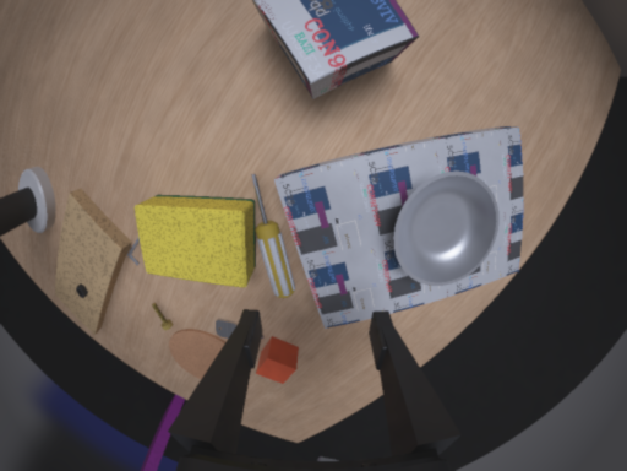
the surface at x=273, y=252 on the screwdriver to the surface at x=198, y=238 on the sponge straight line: 6cm.
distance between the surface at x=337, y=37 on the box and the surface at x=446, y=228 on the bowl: 15.4cm.
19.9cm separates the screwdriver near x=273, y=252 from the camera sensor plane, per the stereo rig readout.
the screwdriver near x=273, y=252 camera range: 19.9cm.
